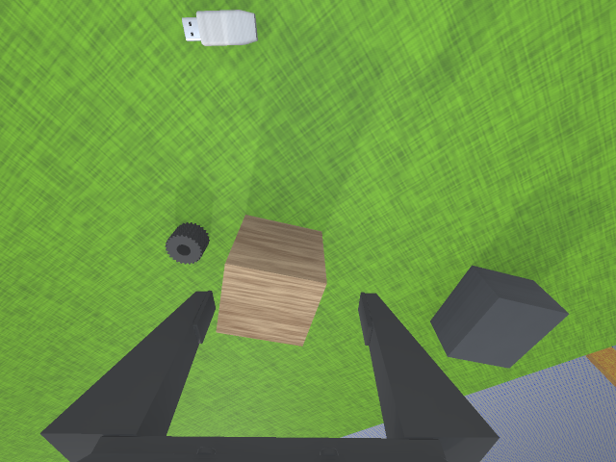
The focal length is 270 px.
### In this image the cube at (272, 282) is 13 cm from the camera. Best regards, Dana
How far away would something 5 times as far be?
That would be 65 cm.

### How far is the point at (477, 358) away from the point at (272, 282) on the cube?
It comes to 16.1 cm.

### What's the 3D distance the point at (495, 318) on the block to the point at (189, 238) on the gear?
19.1 cm

